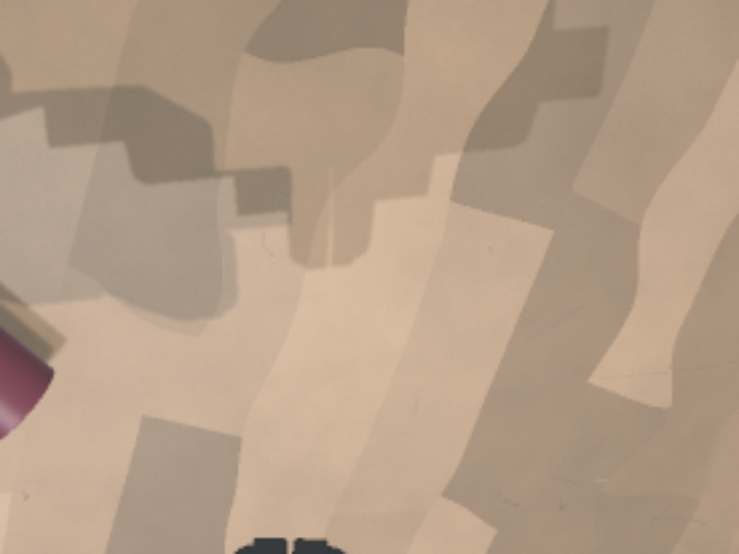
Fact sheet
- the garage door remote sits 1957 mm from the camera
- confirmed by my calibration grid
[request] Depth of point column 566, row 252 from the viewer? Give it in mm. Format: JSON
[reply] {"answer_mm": 261}
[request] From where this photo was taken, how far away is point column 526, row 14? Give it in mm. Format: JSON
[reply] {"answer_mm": 235}
